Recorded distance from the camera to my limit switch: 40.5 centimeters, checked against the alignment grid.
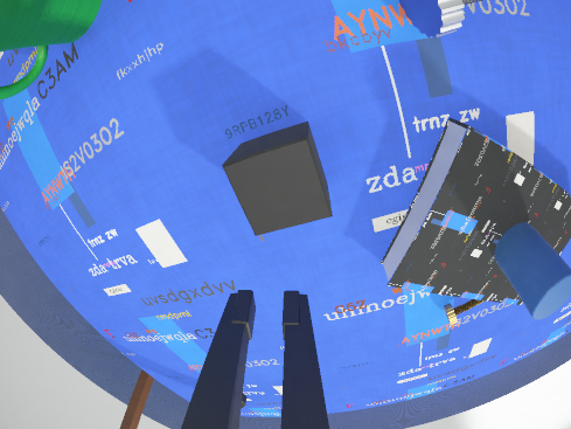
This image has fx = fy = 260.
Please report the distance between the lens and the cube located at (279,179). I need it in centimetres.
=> That's 13.7 cm.
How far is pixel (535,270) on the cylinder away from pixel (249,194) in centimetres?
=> I get 20.2 cm.
